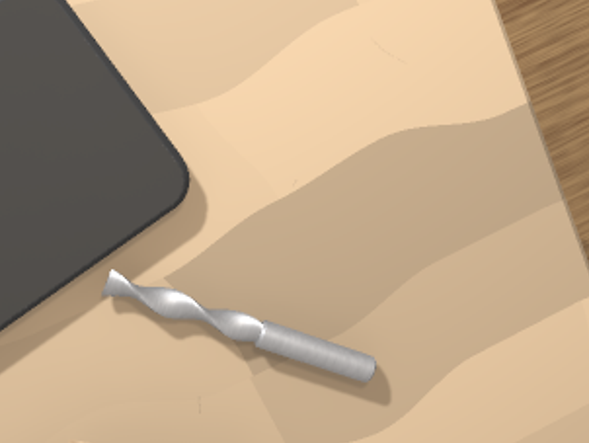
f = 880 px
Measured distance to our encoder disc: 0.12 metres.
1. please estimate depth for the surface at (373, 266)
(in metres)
0.29
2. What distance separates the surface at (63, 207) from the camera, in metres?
0.262
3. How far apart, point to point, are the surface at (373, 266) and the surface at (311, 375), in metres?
0.043
